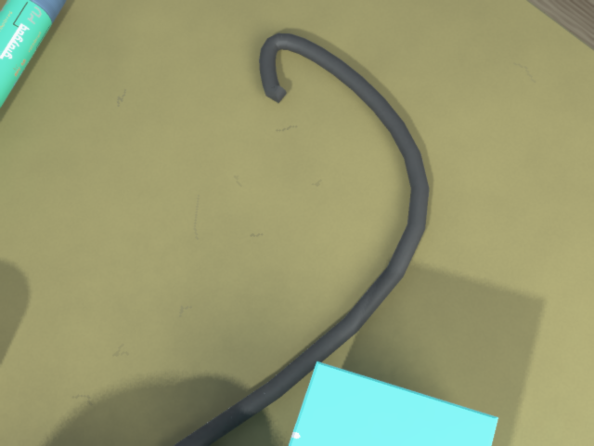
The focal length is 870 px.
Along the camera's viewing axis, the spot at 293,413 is 10.5 inches out.
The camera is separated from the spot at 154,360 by 11 inches.
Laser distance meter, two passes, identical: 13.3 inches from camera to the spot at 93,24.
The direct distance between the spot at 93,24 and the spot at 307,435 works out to 7.7 inches.
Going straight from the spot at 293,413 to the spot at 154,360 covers 1.9 inches.
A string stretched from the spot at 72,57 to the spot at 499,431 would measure 8.1 inches.
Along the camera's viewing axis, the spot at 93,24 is 13.3 inches out.
